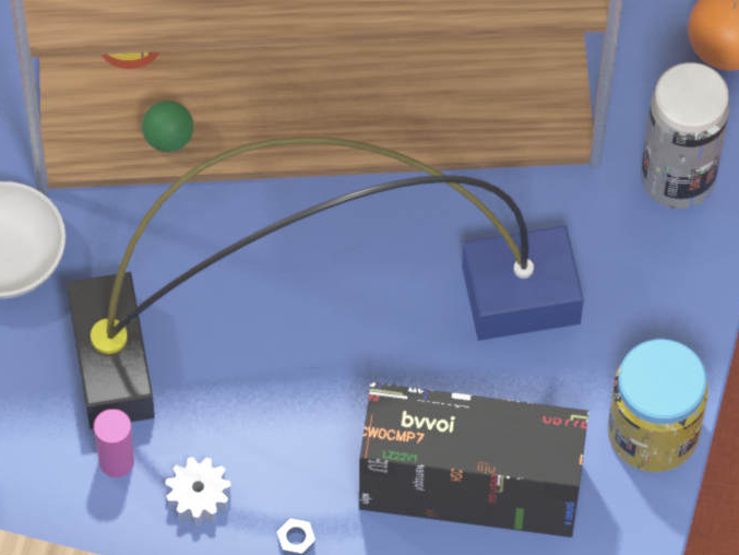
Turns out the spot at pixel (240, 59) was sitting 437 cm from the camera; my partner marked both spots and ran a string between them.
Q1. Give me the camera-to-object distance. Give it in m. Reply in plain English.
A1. It's 4.37 m away.

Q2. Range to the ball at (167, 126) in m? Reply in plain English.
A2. The depth is 4.27 m.

